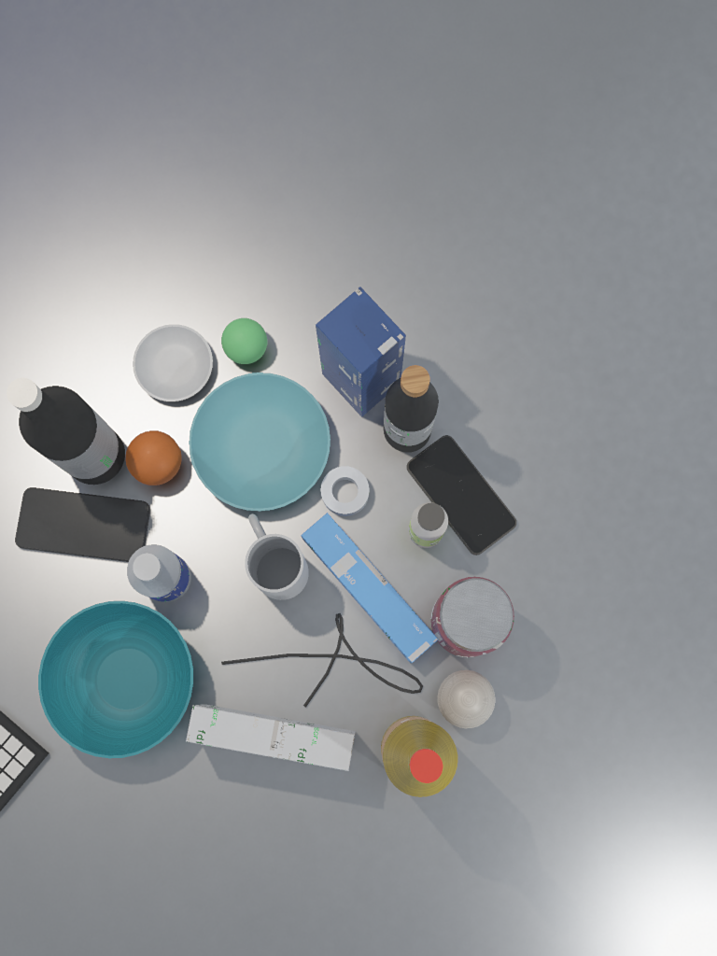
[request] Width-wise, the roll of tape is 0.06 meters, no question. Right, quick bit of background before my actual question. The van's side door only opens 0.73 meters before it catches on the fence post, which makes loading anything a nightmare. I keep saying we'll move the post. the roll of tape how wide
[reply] 0.06 meters
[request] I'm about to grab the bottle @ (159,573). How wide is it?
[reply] 0.06 meters
